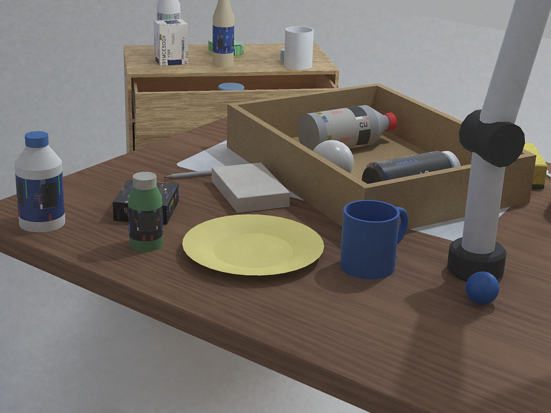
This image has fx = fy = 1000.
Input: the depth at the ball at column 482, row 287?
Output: That's 116.5 cm.
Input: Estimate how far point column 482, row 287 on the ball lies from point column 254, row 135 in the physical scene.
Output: Somewhere around 52.8 cm.
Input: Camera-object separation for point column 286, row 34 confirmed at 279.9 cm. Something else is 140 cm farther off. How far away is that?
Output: That would be 419.9 cm.
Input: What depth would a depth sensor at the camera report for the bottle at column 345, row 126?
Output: Depth: 161.1 cm.
